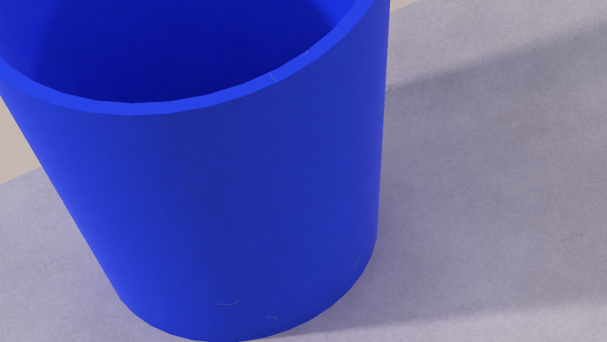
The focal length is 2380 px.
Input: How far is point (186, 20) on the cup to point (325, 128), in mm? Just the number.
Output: 70
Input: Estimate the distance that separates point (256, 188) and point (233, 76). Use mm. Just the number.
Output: 71
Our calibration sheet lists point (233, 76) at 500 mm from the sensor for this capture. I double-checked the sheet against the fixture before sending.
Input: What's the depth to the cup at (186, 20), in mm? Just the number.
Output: 491
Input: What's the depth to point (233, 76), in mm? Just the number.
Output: 500
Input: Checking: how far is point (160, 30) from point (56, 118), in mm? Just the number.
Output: 74
